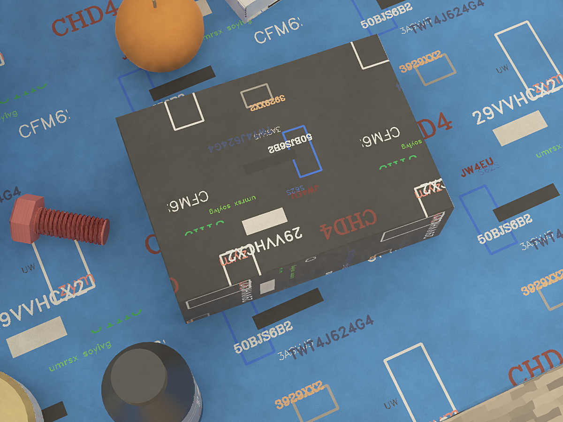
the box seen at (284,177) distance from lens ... 65 cm
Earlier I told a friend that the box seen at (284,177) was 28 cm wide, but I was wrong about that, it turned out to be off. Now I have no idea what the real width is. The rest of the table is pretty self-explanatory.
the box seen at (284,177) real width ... 19 cm
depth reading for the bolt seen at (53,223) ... 68 cm
